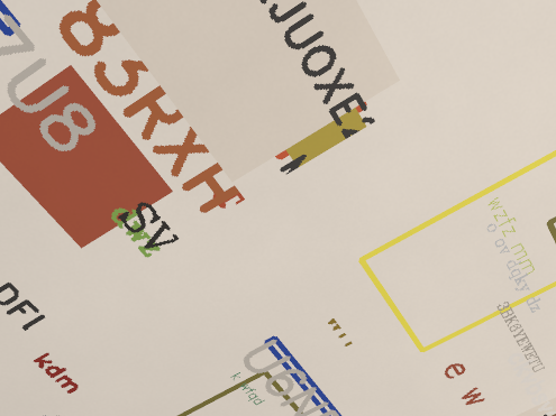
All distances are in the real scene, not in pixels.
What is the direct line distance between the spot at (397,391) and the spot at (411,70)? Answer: 9.5 centimetres
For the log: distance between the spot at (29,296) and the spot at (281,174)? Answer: 7.1 centimetres
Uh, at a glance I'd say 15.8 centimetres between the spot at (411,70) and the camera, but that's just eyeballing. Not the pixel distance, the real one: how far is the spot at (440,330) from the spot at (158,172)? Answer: 8.8 centimetres
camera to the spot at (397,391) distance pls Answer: 19.6 centimetres
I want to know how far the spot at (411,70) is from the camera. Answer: 15.2 centimetres
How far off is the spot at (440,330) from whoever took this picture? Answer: 18.7 centimetres
